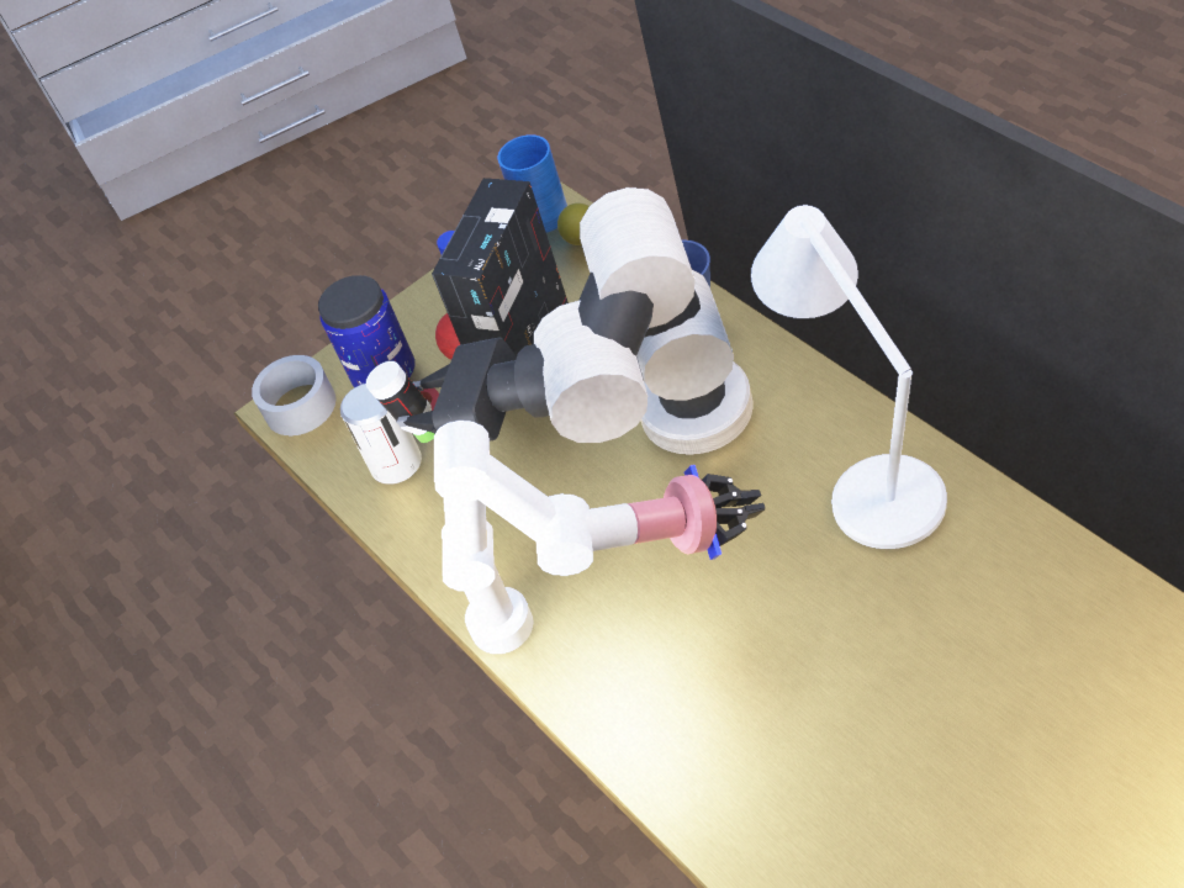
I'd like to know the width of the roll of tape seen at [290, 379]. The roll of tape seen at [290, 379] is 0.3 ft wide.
0.3 ft.

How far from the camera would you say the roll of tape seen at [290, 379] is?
6.5 ft.

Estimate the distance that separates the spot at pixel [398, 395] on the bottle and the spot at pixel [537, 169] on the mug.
1.5 ft.

